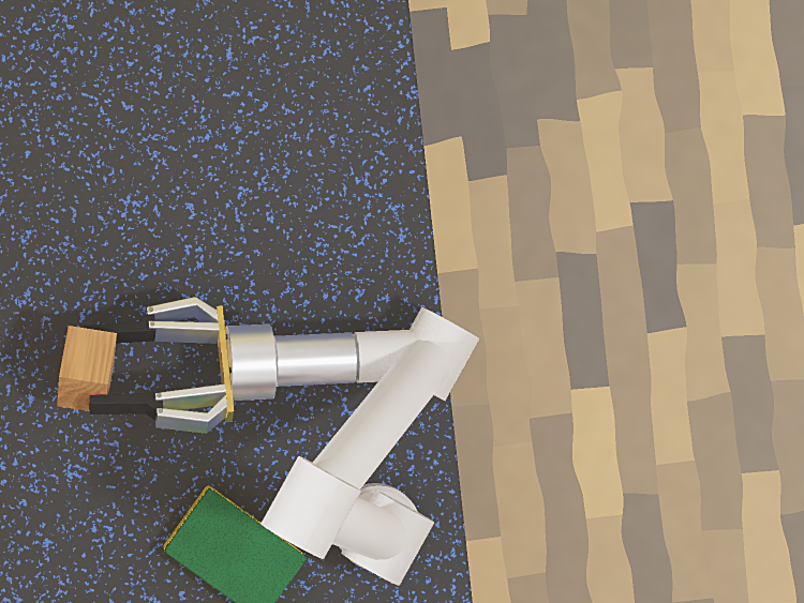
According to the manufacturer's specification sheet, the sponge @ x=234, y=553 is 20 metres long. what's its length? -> 20 metres can't be right. It looks like about 0.1 metres.
